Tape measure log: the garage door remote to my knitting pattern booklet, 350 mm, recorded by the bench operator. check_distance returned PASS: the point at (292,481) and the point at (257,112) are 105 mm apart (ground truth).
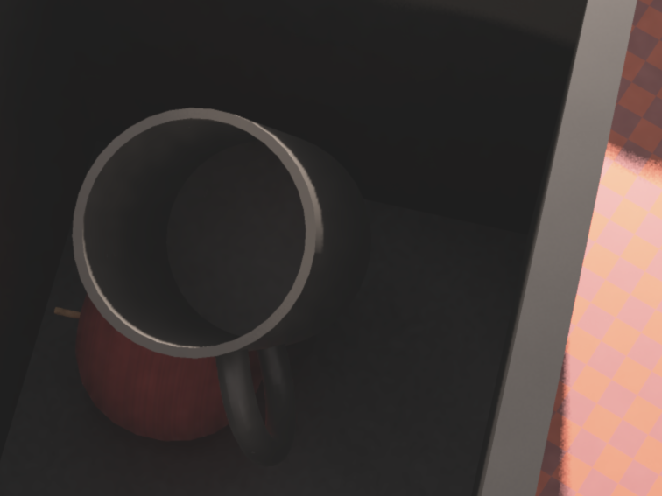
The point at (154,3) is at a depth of 529 mm.
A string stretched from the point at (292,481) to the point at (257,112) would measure 105 mm.
